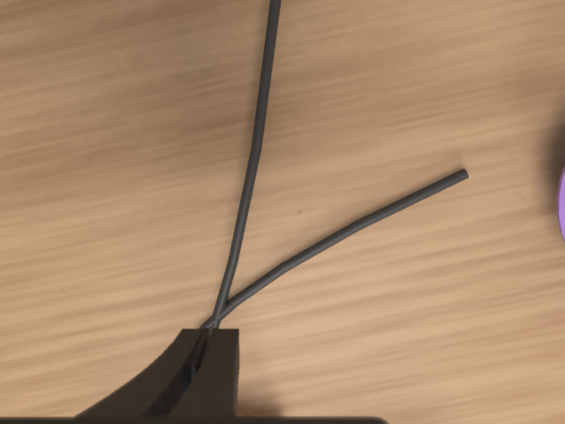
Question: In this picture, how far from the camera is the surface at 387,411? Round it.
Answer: roughly 0.26 m

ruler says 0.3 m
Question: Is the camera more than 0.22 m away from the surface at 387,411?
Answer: yes

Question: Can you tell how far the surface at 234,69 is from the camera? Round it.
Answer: roughly 0.27 m

